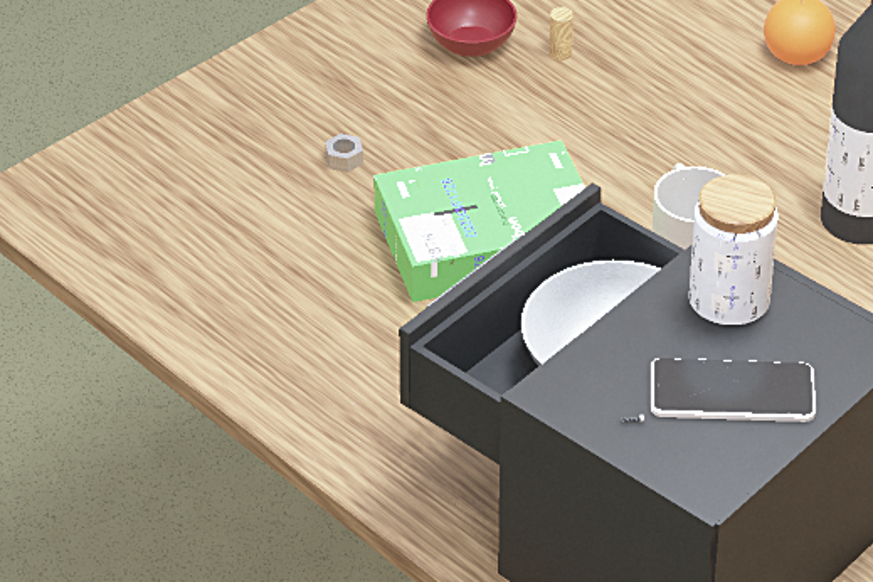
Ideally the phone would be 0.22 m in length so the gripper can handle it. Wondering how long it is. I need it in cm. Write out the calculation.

Distance from the camera ≈ 274.9 cm
Edges: (651, 387), (814, 392)
Span in pixels = √((814 - 651)² + (392 - 387)²) = 163 px
Focal length ≈ 3040 px
Physical span = distance from the camera · span in pixels / focal length = 274.9 · 163 / 3040 = 14.7 cm
